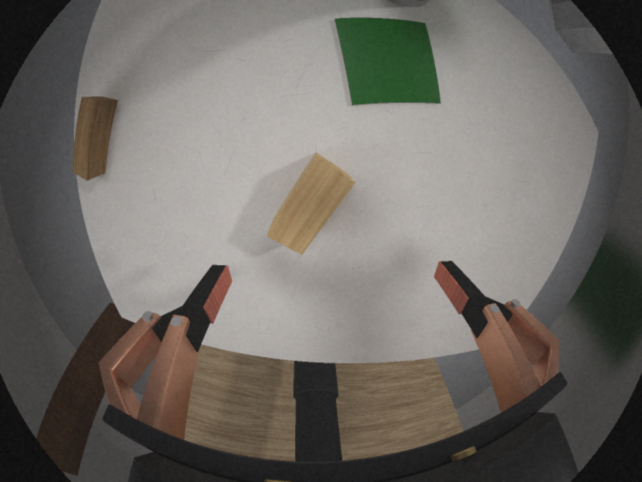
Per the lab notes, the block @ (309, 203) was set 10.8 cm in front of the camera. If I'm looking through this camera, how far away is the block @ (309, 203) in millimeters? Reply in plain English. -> 108 mm, going by the figure you gave.
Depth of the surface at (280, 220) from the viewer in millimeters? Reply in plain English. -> The depth is 111 mm.
